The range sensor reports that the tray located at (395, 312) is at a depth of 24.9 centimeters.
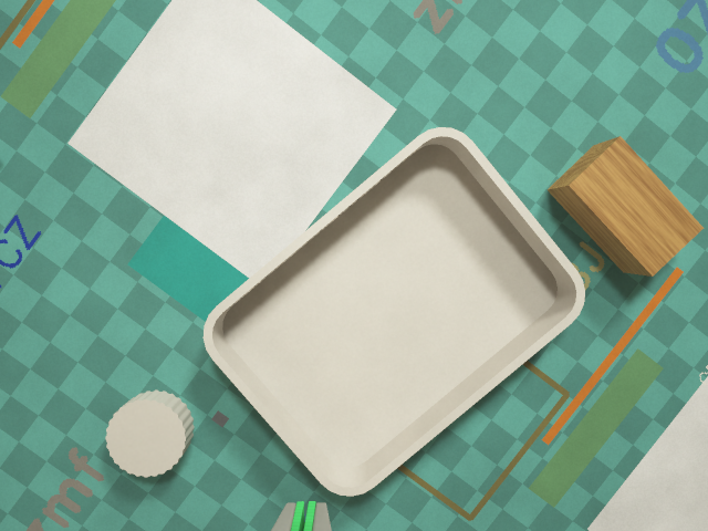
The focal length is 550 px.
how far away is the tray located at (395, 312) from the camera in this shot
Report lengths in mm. 249 mm
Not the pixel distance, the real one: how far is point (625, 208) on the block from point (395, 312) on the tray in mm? 106 mm
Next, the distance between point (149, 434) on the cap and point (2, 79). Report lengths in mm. 168 mm
